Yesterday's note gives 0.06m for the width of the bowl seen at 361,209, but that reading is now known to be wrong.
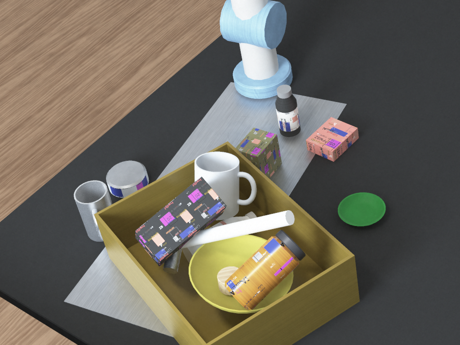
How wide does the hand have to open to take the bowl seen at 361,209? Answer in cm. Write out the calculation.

Distance from the camera ≈ 189.5 cm
Endpoints: (338, 209), (385, 209)
Size in the image = 385 − 338 = 47 px
Focal length ≈ 990 px
Actual size = distance from the camera × size in the image ÷ focal length = 189.5 × 47 ÷ 990 = 9.0 cm
